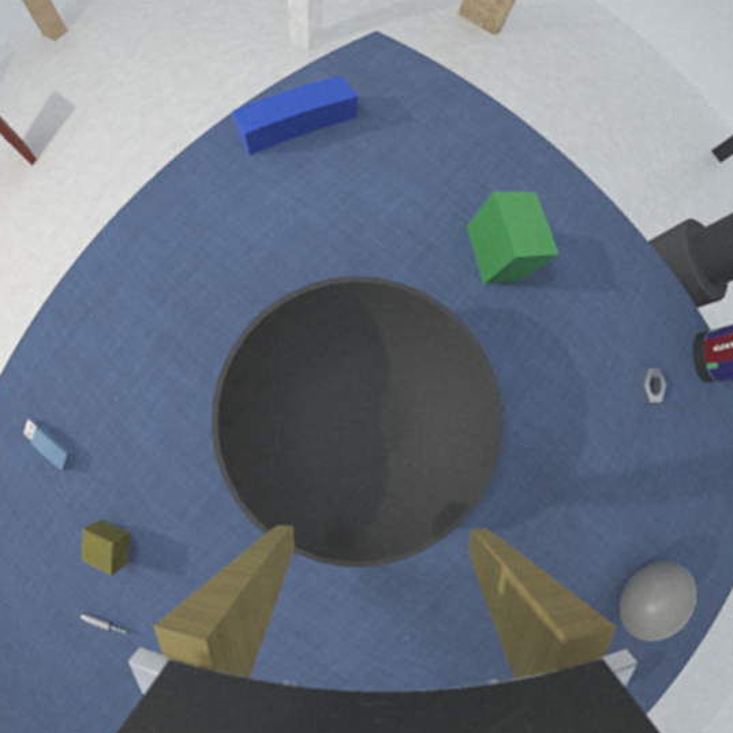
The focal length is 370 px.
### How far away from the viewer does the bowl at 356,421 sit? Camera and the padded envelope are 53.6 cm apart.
roughly 20.2 cm

